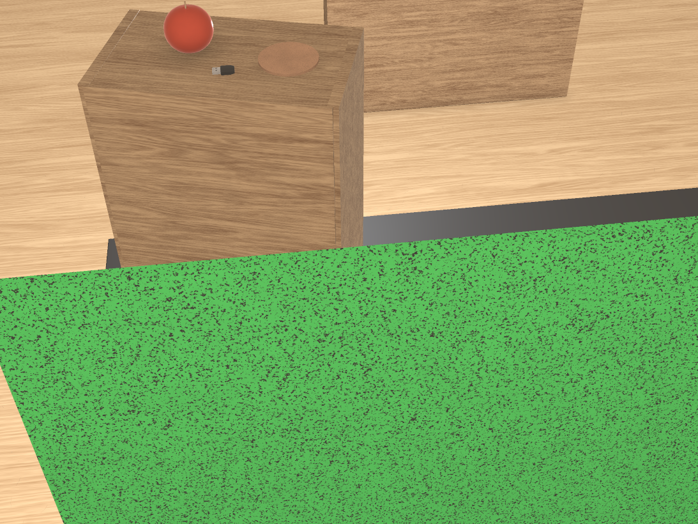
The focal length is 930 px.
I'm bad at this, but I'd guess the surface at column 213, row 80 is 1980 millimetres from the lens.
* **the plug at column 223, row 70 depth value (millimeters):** 1316
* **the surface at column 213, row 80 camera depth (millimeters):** 1310
